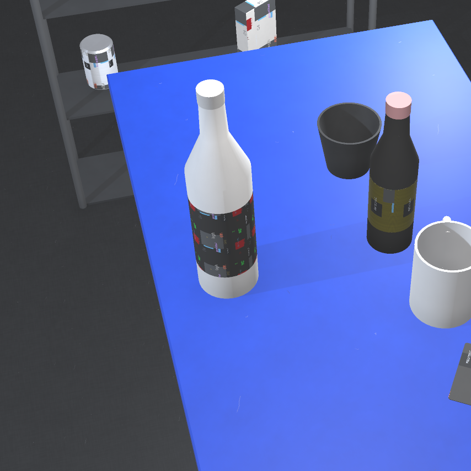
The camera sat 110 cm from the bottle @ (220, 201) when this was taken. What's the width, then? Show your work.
Depth ≈ 110.0 cm, as given
Edge pixels: (187, 193), (252, 184)
Size in the image = √((252 − 187)² + (193 − 184)²) = 66 px
Focal length ≈ 1030 px
Real size = depth × size in the image / focal length = 110.0 × 66 / 1030 = 7.0 cm
